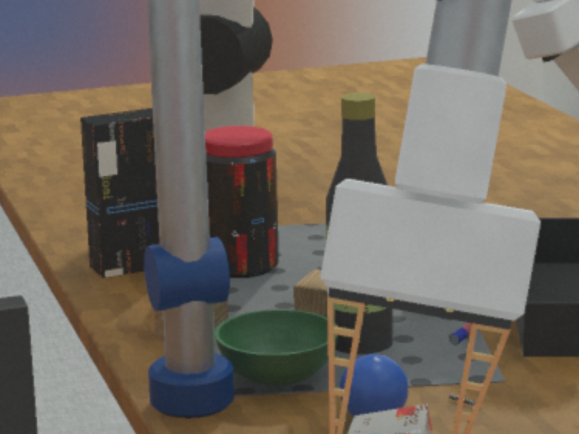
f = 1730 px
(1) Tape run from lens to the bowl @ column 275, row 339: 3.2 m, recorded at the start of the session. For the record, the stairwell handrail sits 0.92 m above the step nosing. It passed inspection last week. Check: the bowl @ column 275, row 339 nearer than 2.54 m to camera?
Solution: no
